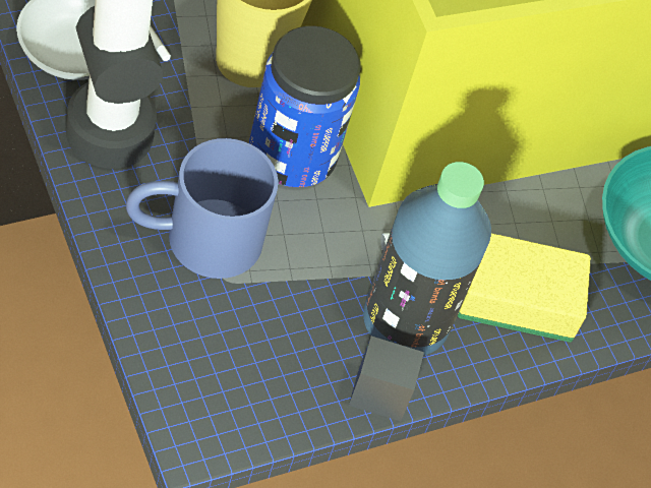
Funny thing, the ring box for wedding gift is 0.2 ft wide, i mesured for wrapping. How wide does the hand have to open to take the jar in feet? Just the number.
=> 0.2
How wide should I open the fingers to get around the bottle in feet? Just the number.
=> 0.2
